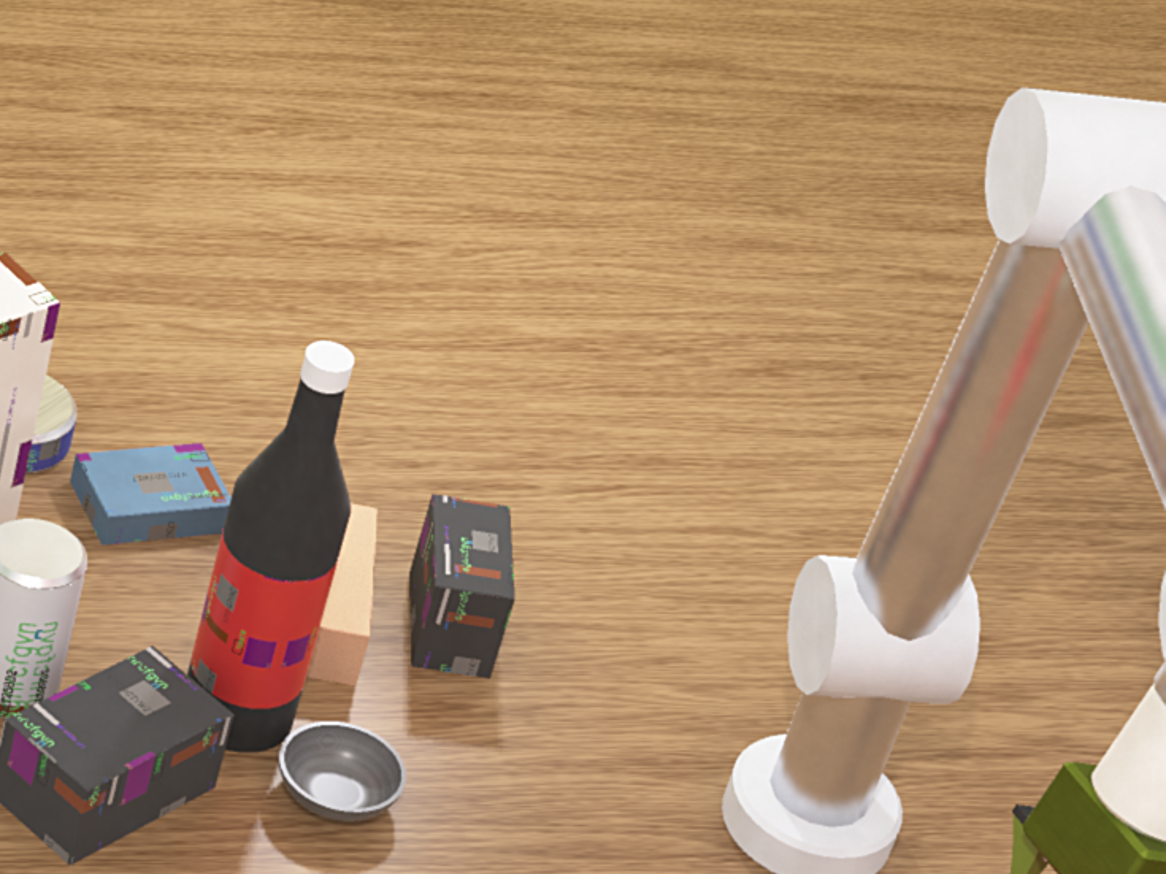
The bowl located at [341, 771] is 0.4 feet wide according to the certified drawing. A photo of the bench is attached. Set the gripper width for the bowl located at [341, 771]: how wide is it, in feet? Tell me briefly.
0.4 feet
